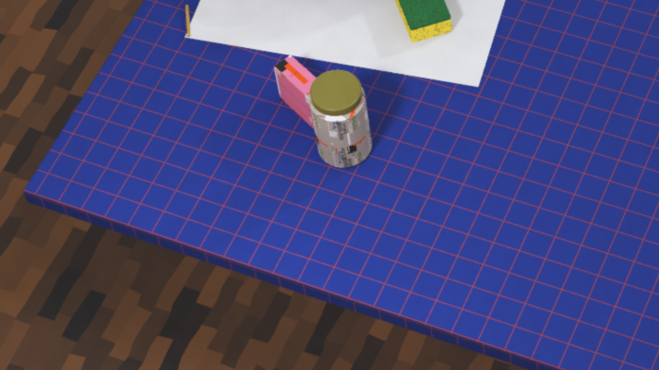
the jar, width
Around 0.07m across.
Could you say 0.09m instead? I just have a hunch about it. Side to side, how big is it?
Around 0.07m across.
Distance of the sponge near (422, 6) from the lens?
Roughly 2.61m from the viewpoint.
